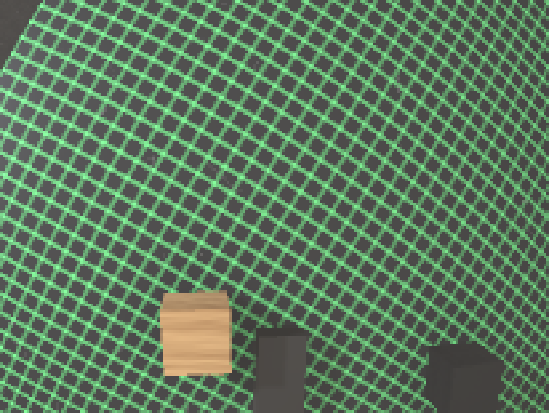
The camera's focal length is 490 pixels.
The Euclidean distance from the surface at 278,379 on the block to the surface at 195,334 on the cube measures 5.8 cm.
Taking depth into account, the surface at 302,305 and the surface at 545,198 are 17.2 cm apart.
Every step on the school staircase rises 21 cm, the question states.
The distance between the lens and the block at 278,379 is 25.2 cm.
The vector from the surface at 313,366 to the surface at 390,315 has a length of 5.4 cm.
